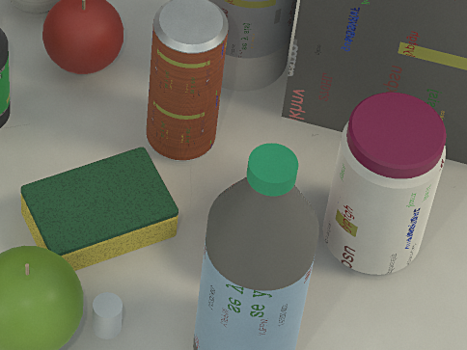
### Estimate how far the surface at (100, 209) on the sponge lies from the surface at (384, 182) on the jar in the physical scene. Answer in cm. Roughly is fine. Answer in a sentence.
In the real scene, the surface at (384, 182) on the jar and the surface at (100, 209) on the sponge are separated by 21cm, point to point.

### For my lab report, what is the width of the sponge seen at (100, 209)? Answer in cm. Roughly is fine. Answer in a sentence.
Edge to edge, the sponge seen at (100, 209) spans 7cm.

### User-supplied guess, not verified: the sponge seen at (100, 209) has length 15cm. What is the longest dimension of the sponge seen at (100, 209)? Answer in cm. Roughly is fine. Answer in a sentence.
The overall length of the sponge seen at (100, 209) works out to 10cm.

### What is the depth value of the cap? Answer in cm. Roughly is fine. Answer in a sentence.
The range from the camera to the cap is 114cm.

